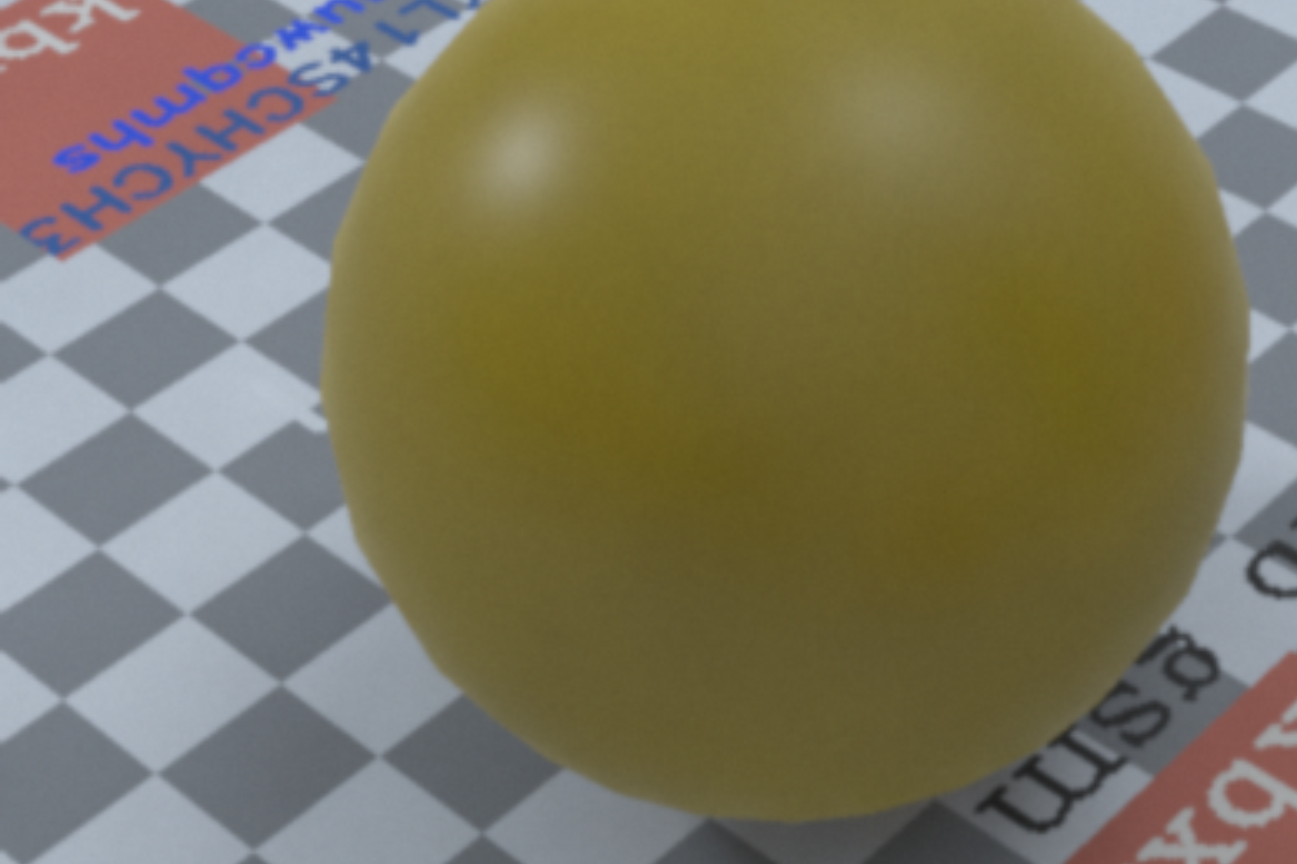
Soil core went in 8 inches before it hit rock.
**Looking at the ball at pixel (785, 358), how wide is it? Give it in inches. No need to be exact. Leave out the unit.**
3

